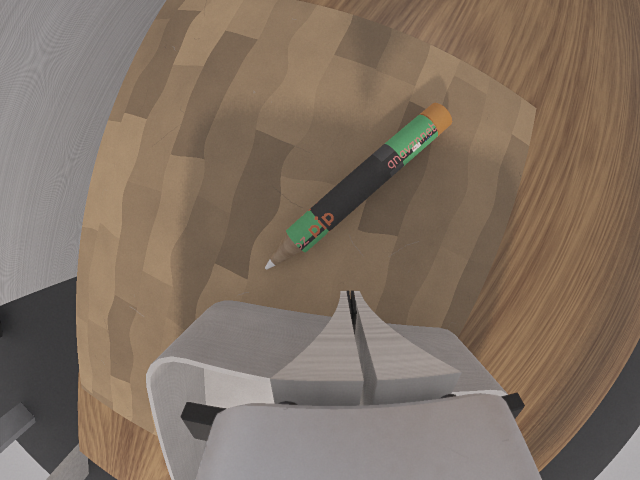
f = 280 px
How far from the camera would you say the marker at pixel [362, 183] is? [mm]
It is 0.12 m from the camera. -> 120
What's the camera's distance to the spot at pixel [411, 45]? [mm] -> 122
